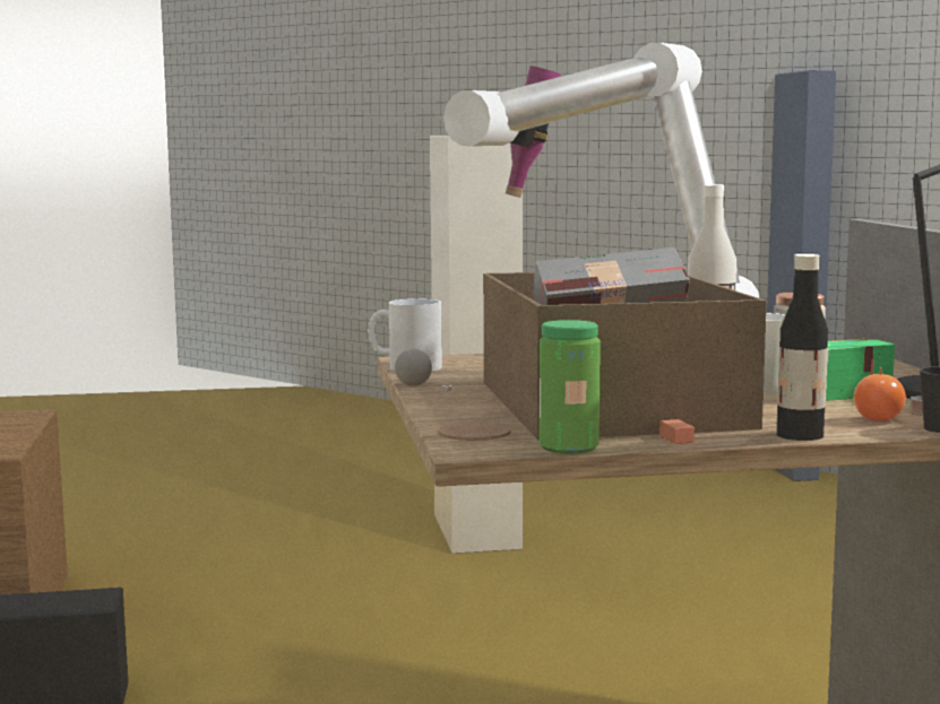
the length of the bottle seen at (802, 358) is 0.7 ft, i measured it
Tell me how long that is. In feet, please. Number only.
0.7
